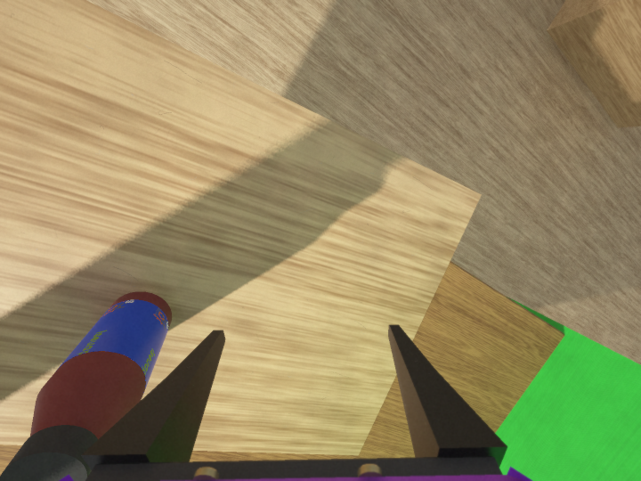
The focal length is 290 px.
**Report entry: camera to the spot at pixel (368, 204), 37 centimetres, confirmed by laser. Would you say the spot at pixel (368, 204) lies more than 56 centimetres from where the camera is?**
No.

